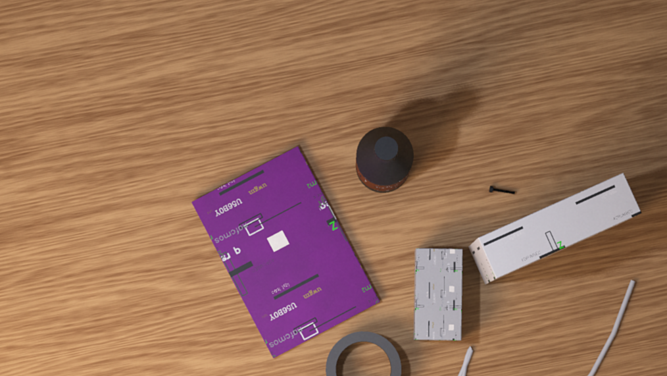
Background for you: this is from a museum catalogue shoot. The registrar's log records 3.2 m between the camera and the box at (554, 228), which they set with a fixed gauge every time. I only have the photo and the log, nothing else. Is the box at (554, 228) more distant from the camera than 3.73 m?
No
